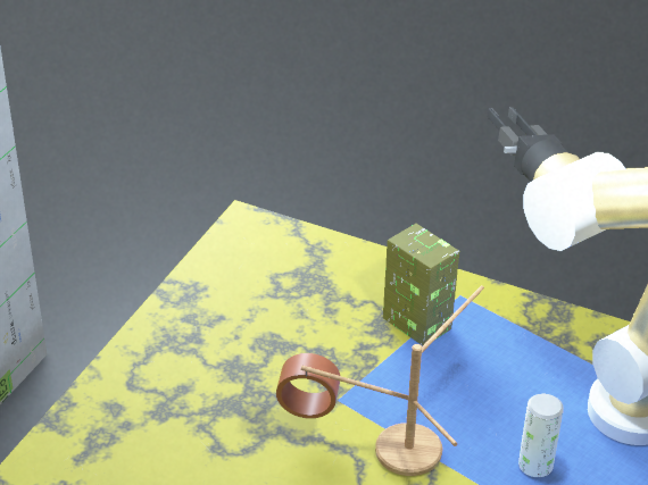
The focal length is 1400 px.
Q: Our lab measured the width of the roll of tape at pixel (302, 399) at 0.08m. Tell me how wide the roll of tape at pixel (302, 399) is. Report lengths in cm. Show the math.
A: True span ≈ 8.0 cm (given)
So the width is 8.0 cm.
